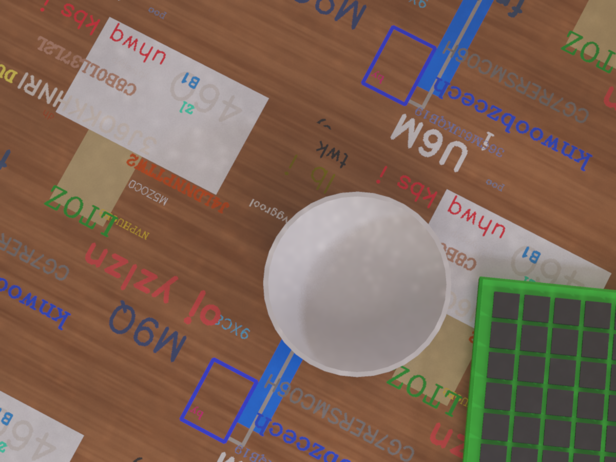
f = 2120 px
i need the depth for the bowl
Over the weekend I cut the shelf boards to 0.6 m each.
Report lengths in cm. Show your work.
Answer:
Real size ≈ 11.4 cm
Edges: (291, 218), (422, 349)
Apparent size = √((422 - 291)² + (349 - 218)²) = 185 px
Distance = focal length × real size / apparent size = 2120 × 11.4 / 185 = 130.6 cm
